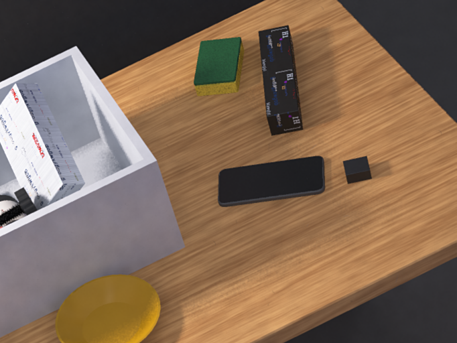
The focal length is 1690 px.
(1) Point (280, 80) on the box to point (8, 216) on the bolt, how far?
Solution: around 0.47 m
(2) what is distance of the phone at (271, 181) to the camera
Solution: around 2.39 m
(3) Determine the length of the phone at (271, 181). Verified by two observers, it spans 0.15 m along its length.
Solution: 0.15 m
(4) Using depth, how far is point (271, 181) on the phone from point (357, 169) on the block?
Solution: around 0.12 m
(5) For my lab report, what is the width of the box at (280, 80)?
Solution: around 0.05 m
